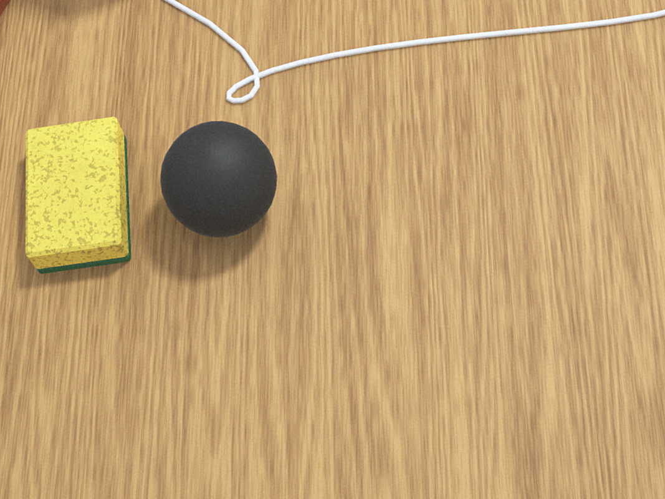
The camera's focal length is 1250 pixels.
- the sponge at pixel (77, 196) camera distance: 73 cm
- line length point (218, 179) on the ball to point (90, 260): 10 cm
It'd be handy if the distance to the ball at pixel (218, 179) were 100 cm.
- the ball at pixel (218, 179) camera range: 68 cm
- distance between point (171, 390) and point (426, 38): 27 cm
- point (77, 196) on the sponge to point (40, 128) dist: 5 cm
